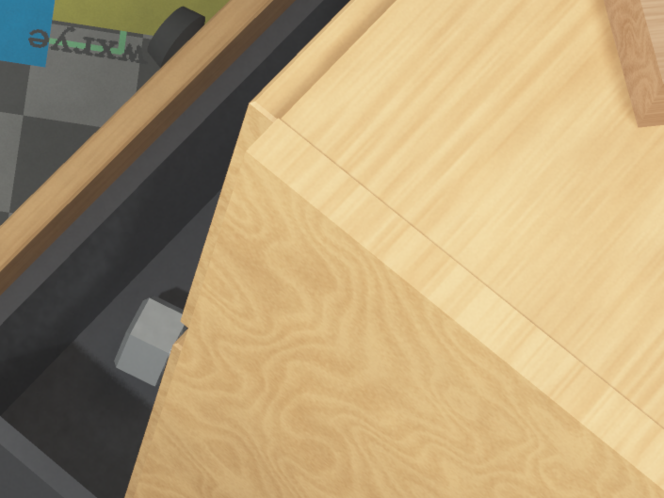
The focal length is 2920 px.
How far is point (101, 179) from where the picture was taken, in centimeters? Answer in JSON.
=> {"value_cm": 108.4}
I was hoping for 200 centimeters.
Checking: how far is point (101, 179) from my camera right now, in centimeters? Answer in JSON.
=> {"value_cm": 108.4}
